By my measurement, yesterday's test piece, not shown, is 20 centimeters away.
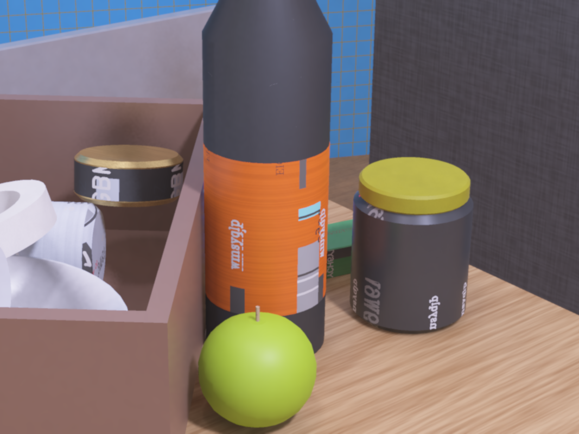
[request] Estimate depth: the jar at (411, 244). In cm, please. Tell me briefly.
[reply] The depth is 93.6 centimeters.
